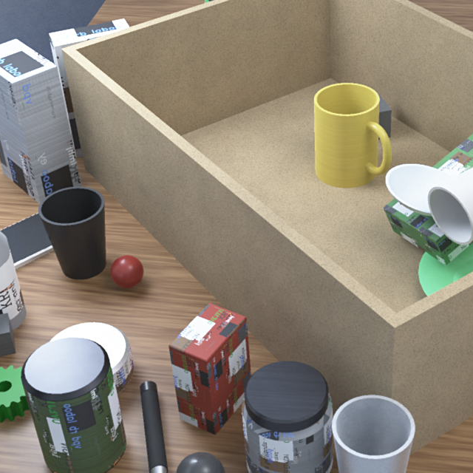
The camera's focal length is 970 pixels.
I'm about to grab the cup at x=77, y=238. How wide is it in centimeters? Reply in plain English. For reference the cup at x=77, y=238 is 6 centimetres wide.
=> That's given as 6 centimeters.
